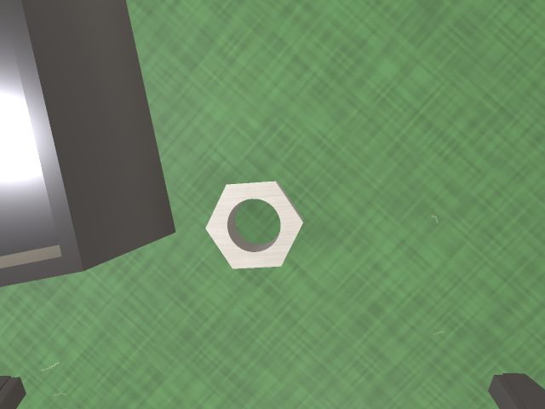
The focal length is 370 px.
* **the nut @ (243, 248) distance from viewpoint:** 169 mm
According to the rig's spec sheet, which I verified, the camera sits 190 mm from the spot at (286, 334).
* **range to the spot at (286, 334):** 190 mm
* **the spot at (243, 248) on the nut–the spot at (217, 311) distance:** 44 mm
